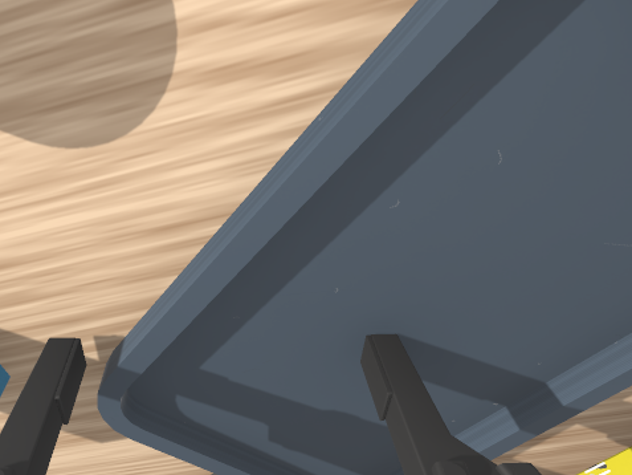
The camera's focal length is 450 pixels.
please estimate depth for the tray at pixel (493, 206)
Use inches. 4.7 in from the camera.
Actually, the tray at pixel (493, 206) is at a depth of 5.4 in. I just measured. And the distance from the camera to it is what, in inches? It's 5.4 in away.
